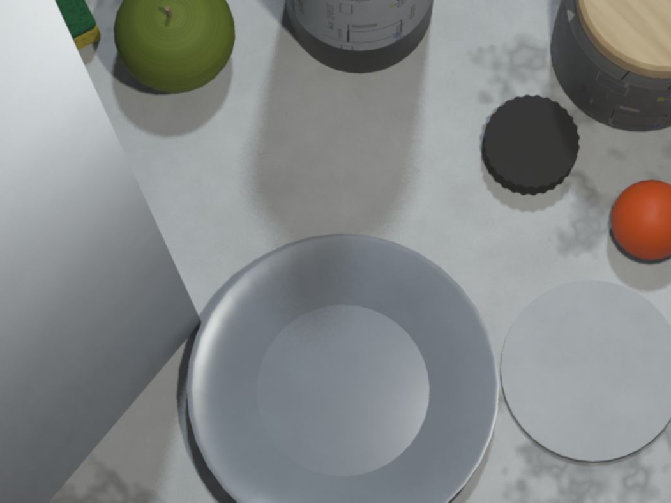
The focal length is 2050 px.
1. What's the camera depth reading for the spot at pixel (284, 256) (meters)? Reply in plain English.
Its depth is about 1.018 m.
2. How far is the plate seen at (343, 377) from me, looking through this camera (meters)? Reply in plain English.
1.018 m or so.
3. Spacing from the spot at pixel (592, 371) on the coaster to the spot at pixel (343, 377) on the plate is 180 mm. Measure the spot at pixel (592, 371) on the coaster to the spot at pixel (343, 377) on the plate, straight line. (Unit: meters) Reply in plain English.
The answer is 0.18 m.
